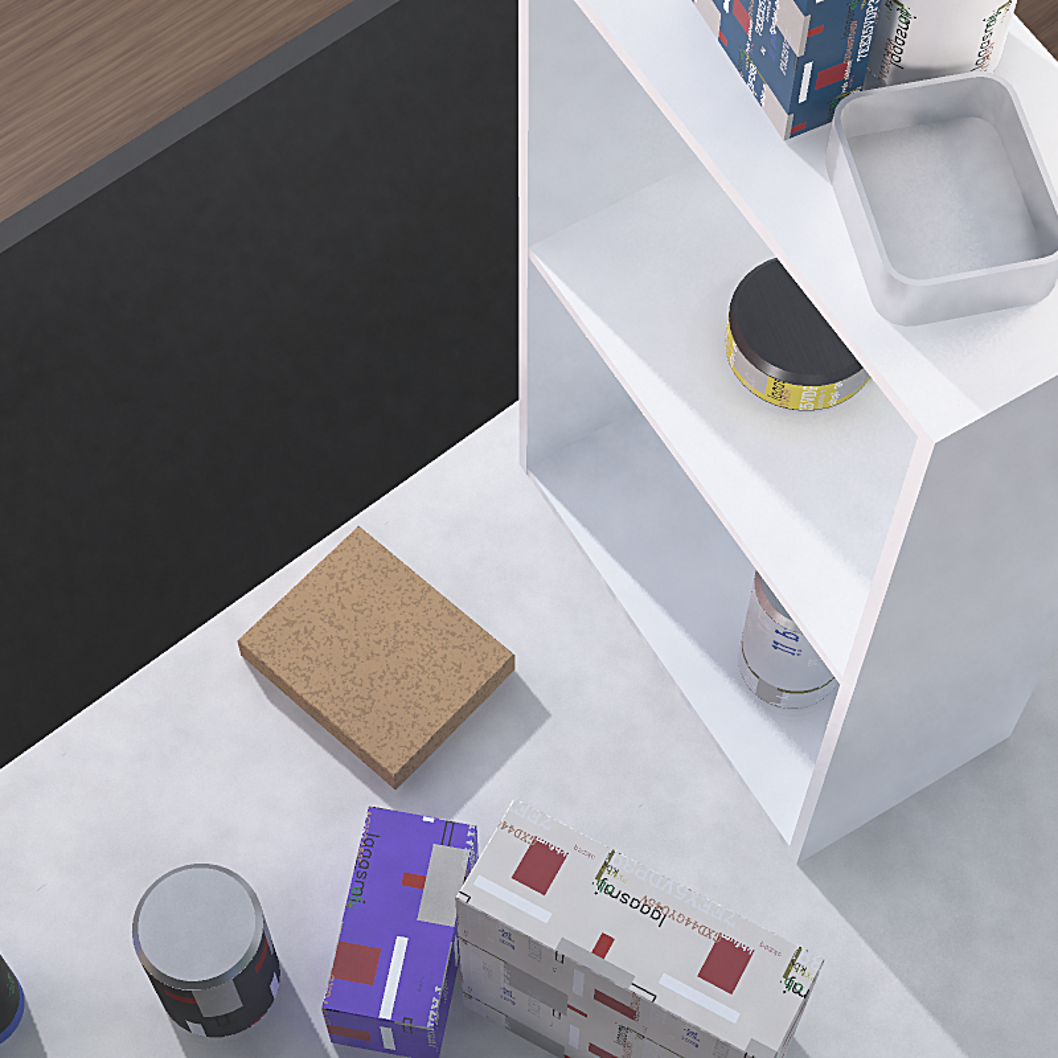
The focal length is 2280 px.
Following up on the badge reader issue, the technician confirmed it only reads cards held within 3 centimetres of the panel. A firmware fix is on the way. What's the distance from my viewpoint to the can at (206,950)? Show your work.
Actual size ≈ 7.1 cm
Edges: (149, 979), (265, 921)
Size in pixels = sqrt((265 - 149)^2 + (979 - 921)^2) = 130 px
Distance from the camera = focal length * actual size / size in pixels = 2280 * 7.1 / 130 = 124.5 cm
